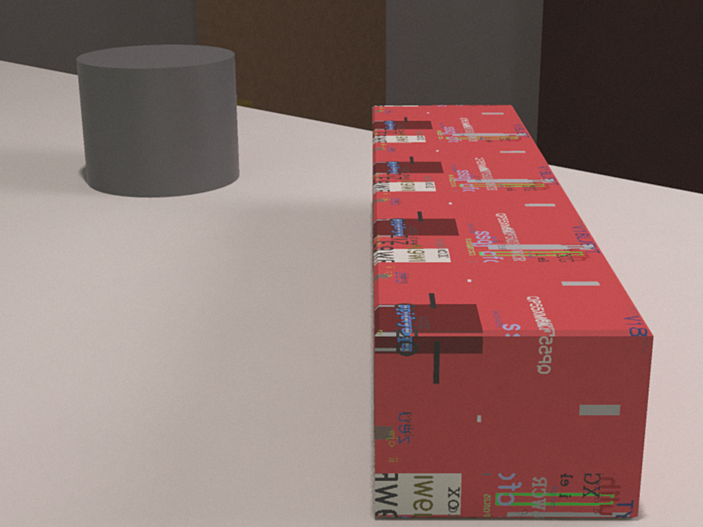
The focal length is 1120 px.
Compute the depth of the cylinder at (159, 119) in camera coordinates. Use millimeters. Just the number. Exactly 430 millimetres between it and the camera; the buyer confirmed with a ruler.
430
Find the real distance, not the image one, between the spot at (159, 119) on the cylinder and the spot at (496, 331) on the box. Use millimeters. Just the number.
255
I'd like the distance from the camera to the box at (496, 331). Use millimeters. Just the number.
206
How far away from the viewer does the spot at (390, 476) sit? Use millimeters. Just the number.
216
